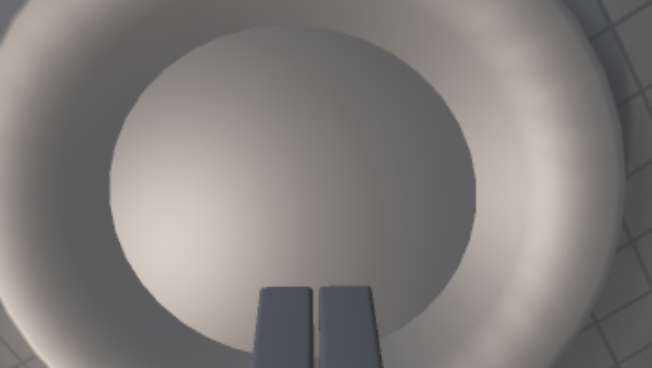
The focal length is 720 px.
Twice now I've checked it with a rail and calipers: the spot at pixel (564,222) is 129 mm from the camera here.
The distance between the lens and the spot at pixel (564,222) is 129 mm.
